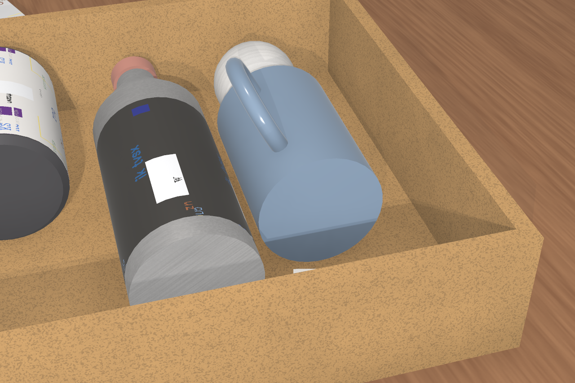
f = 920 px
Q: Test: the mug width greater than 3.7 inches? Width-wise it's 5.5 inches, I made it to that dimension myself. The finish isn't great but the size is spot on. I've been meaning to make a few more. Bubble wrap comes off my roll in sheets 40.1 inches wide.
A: Yes
